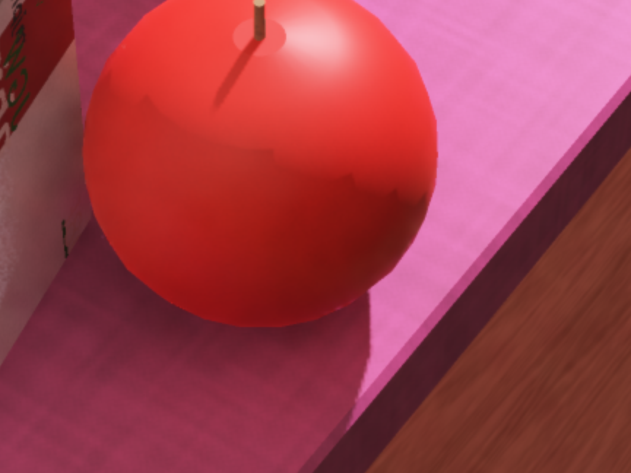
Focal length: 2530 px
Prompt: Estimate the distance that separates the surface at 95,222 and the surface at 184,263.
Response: 6.5 cm

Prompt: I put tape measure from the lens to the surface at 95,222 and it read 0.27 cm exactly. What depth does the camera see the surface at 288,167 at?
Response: 52.2 cm

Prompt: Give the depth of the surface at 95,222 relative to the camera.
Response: That 0.27 cm doesn't fit this picture. I'd estimate 59.3 cm.

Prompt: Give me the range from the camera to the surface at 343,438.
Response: 55.9 cm

